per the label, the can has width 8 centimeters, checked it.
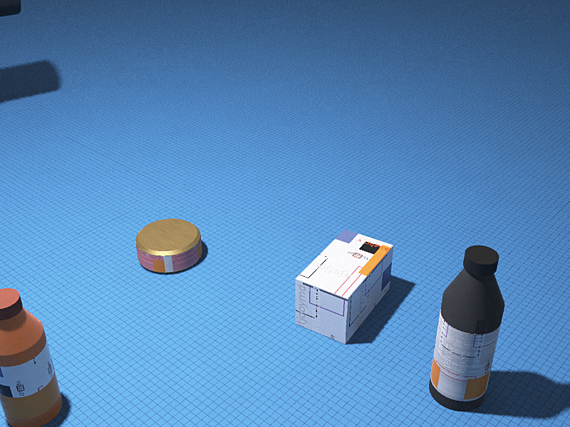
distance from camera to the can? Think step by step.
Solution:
Actual size = 8.0 cm (given)
Edges: (136, 248), (201, 242)
Apparent size = sqrt((201 - 136)^2 + (248 - 242)^2) = 65 px
Focal length: about 680 px
Distance from the camera = focal length * actual size / apparent size = 680 * 8.0 / 65 = 83.7 cm
